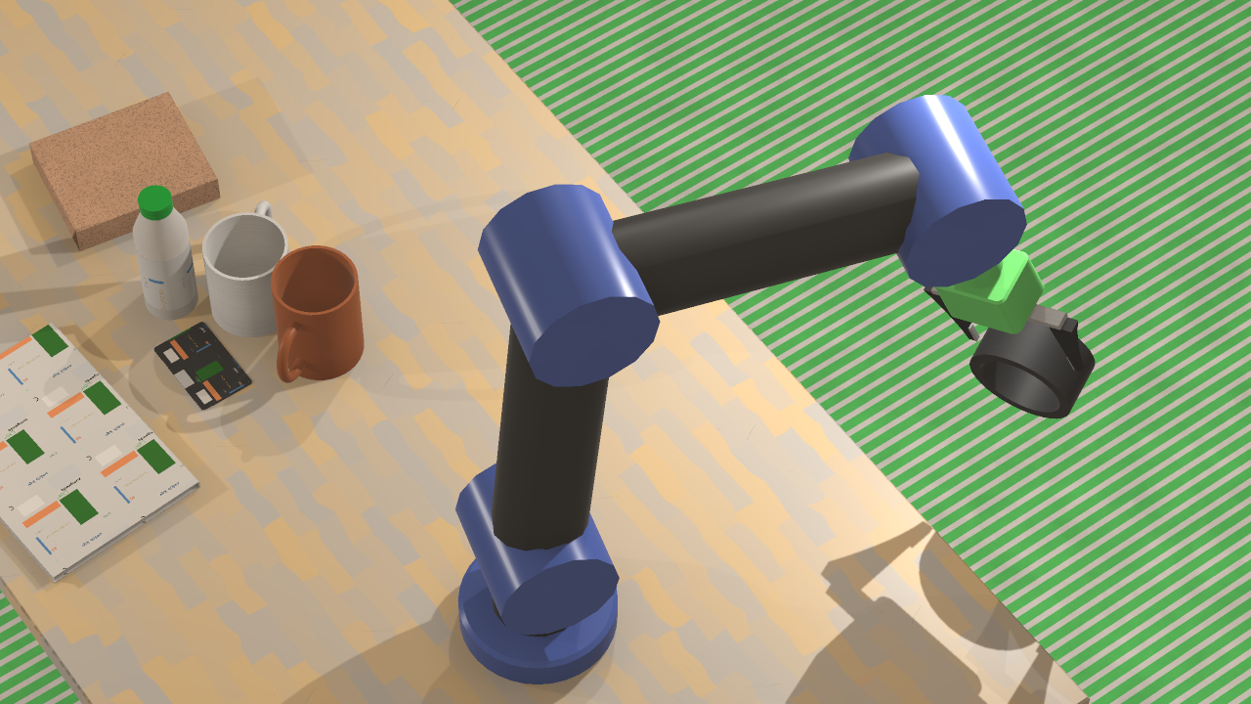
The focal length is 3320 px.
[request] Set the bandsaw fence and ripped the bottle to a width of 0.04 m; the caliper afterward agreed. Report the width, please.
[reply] 0.04 m
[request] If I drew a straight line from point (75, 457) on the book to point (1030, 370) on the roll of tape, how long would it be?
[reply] 0.72 m
